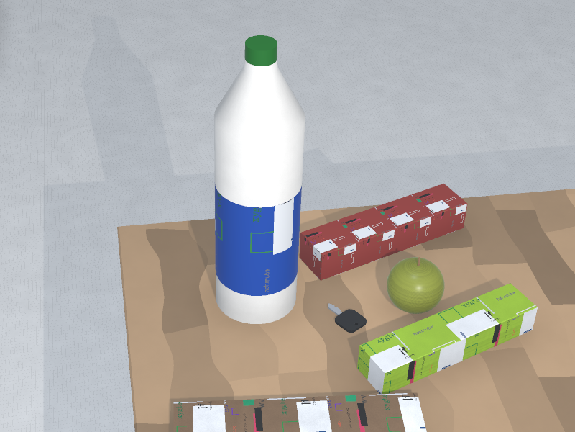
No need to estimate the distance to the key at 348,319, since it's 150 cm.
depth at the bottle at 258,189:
135.1 cm.
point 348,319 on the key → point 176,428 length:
31.5 cm.
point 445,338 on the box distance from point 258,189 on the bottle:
32.3 cm.
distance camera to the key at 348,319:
150 cm.
